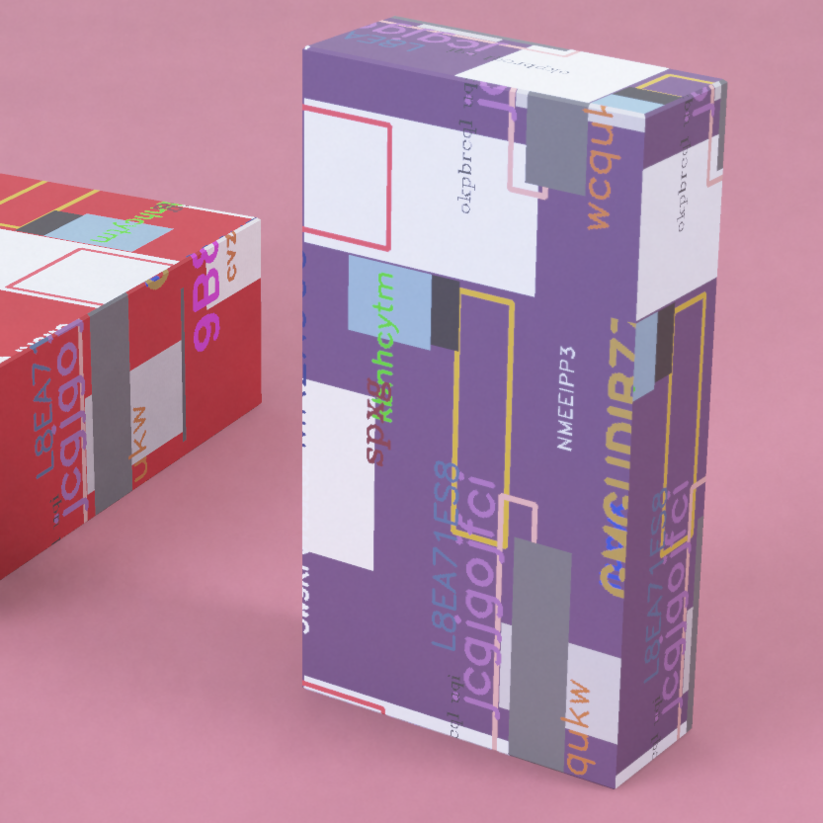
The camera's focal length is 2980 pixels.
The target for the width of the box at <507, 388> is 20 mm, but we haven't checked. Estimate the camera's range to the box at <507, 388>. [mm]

697

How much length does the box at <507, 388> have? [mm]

173

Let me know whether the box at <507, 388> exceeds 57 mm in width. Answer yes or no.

yes

